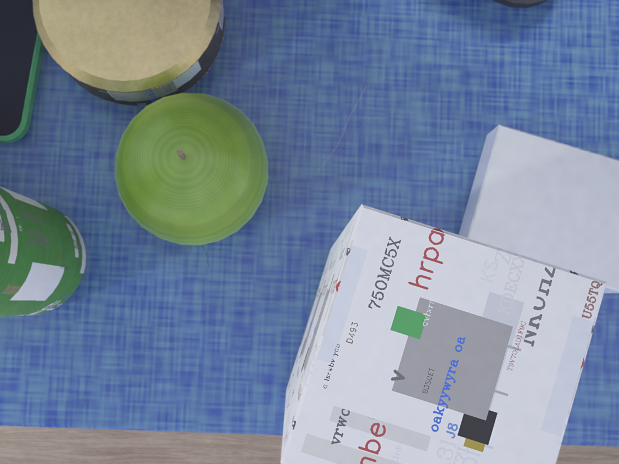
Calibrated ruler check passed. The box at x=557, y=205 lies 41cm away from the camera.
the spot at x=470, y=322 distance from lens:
23cm.
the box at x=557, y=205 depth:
41cm.
